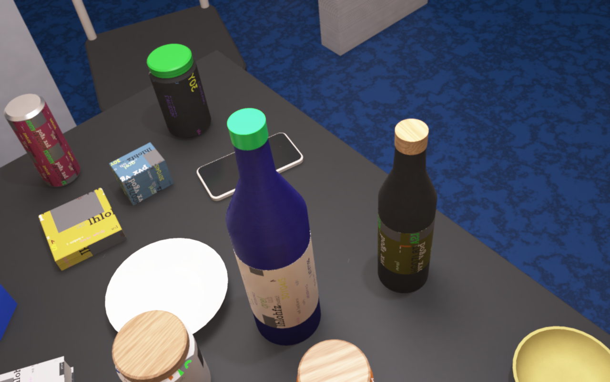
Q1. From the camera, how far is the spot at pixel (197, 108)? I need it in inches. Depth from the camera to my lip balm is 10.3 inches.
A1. The camera is 34.3 inches from the spot at pixel (197, 108).

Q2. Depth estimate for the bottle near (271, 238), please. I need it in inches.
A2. Approximately 20.7 inches.

